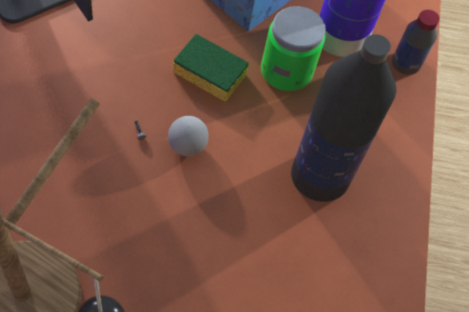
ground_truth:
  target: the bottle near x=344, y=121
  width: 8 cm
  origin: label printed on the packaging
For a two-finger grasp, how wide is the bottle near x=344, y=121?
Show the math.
Real size: about 8.0 cm (from the question)
No estimate is needed, so the answer is 8.0 cm.
